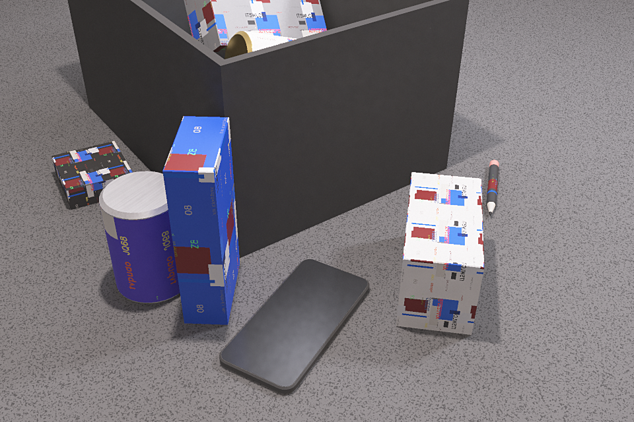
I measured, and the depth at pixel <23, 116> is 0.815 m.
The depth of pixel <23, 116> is 0.815 m.
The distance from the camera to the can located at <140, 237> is 0.535 m.
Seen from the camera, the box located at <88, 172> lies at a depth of 0.687 m.
